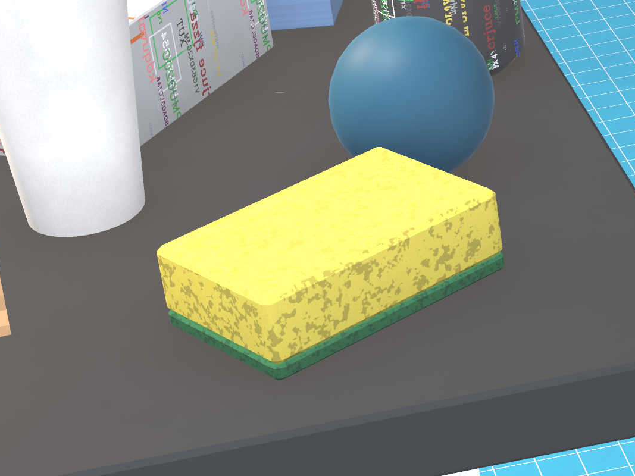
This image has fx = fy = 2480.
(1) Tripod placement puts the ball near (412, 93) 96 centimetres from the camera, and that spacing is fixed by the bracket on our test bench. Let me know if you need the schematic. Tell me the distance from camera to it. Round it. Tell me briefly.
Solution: I'll go with the given 96 centimetres.
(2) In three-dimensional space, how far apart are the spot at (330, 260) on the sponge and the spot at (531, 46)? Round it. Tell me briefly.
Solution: Straight line: 27 centimetres.
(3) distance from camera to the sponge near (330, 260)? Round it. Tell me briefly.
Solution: The camera is 88 centimetres from the sponge near (330, 260).
